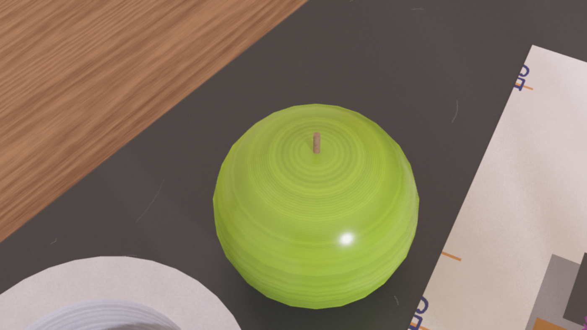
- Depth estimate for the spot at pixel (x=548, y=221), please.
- 39.5cm, roughly.
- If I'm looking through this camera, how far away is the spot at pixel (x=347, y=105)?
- Maybe 43.4cm.
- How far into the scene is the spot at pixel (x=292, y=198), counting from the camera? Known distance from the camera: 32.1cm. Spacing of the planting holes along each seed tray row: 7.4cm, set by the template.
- Based on your figure, 32.1cm.
